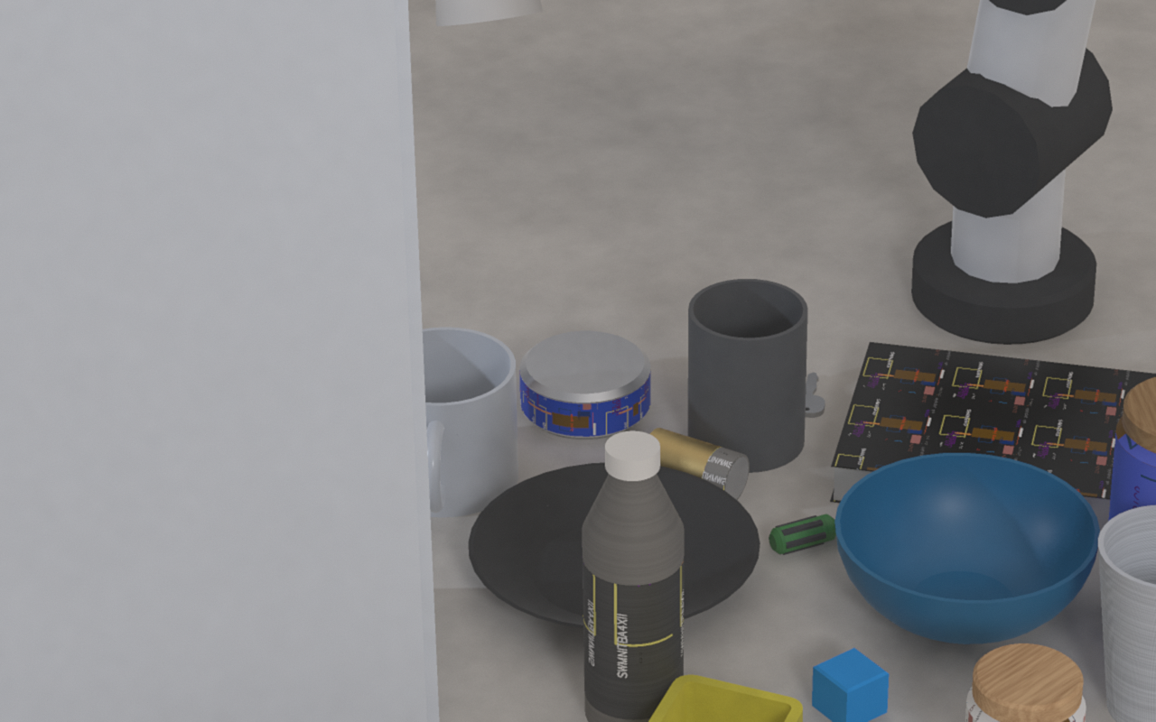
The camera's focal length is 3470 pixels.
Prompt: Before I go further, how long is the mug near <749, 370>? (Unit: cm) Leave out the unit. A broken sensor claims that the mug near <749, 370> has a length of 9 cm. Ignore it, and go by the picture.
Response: 11

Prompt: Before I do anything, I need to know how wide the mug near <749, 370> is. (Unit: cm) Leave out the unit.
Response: 7

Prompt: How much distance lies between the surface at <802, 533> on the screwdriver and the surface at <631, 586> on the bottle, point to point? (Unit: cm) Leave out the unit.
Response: 23

